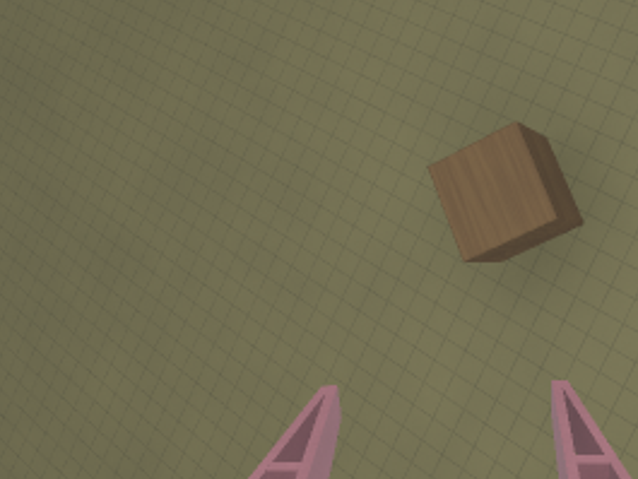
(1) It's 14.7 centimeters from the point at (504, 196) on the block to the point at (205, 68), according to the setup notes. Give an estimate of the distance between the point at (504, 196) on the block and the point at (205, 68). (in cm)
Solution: 14.7 centimeters
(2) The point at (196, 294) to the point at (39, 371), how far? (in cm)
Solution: 8.3 centimeters
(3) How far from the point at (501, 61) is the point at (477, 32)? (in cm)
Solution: 1.3 centimeters
